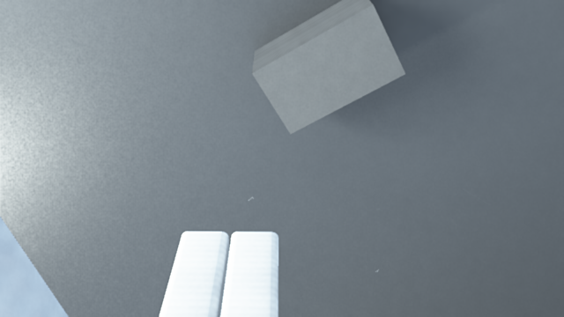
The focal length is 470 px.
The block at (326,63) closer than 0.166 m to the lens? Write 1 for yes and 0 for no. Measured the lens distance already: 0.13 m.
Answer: 1
